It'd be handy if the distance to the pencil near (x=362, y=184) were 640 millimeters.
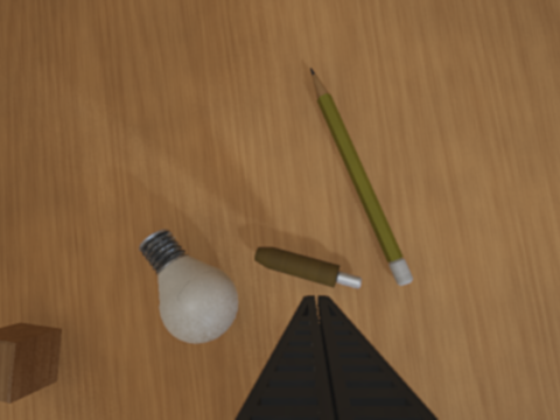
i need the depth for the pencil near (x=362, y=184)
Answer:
Close to 162 millimeters.
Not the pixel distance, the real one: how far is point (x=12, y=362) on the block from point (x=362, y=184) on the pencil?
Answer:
About 187 millimeters, straight-line.
